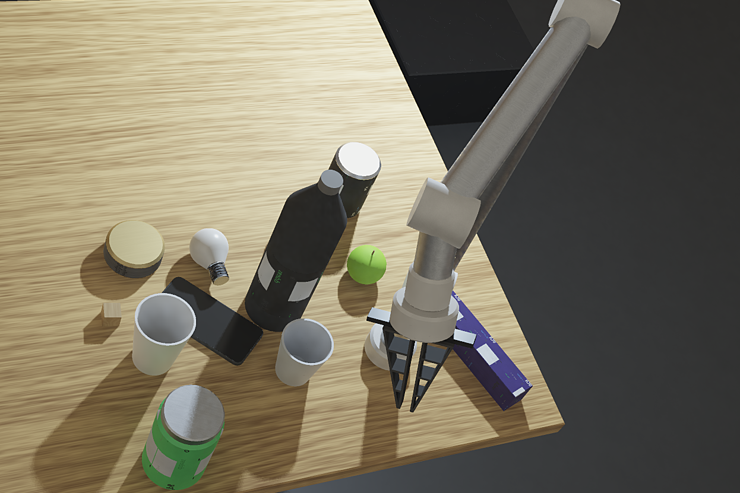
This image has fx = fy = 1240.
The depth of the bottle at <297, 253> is 1.66 m.
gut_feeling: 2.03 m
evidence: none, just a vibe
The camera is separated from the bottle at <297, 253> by 1.66 m.
